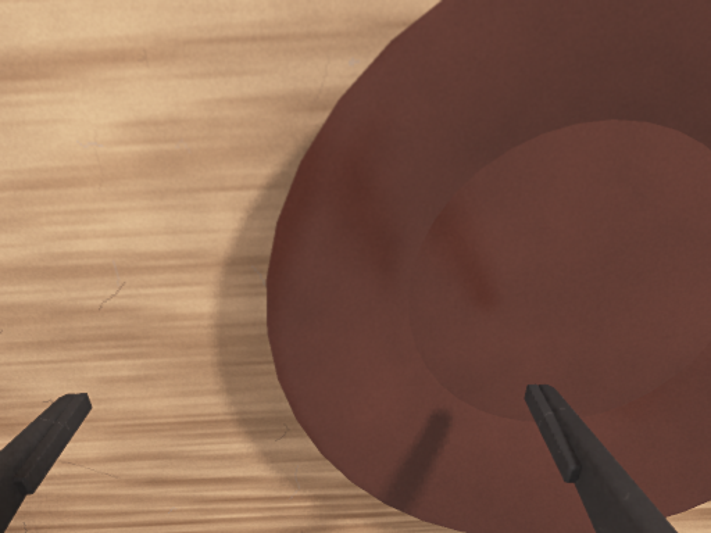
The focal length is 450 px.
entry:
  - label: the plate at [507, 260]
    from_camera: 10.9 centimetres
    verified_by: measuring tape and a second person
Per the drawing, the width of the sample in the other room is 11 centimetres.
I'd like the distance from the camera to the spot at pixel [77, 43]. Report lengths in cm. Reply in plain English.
Seen from the camera, the spot at pixel [77, 43] lies at a depth of 9.1 centimetres.

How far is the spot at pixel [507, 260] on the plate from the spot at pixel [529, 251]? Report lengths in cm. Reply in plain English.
Measured in 3D, the distance from the spot at pixel [507, 260] on the plate to the spot at pixel [529, 251] is 0.6 centimetres.

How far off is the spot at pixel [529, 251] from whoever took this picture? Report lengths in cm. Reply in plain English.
The depth of the spot at pixel [529, 251] is 10.8 centimetres.

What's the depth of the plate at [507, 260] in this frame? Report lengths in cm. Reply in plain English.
The z-distance from the camera to the plate at [507, 260] is 10.9 centimetres.

